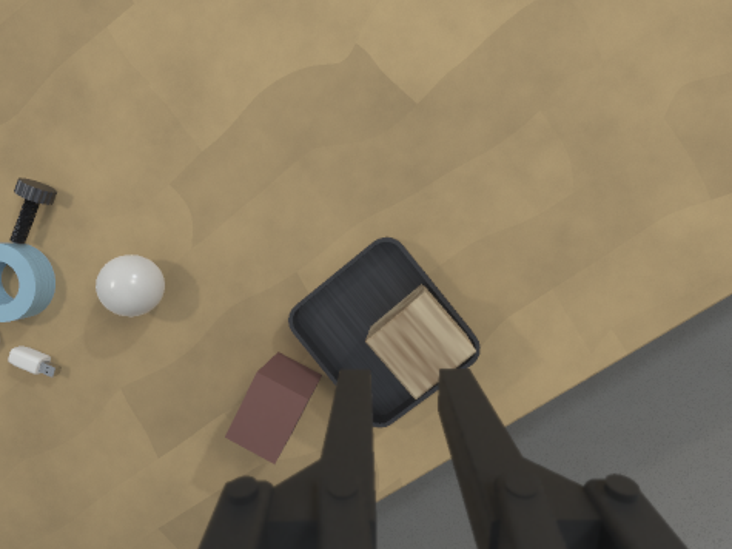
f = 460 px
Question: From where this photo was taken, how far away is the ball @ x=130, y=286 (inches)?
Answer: 11.7

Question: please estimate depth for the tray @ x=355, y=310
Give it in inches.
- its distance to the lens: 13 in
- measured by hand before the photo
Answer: 13

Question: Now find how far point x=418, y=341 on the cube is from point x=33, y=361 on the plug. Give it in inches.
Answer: 11.6

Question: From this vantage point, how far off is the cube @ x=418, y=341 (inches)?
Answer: 11

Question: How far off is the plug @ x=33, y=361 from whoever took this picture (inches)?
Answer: 13.6

